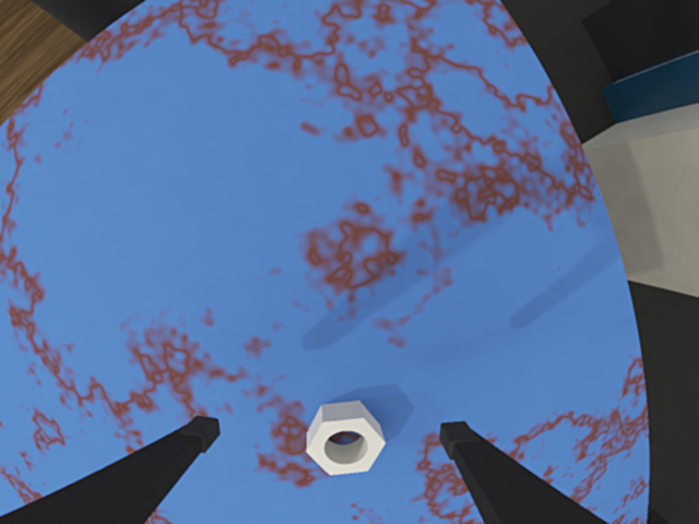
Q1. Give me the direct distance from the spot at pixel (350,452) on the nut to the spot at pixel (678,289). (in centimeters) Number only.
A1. 124

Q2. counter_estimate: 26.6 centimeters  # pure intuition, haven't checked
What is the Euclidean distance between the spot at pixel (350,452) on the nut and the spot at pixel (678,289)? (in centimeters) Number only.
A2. 124

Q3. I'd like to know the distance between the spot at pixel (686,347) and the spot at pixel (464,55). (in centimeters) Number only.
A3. 217.8

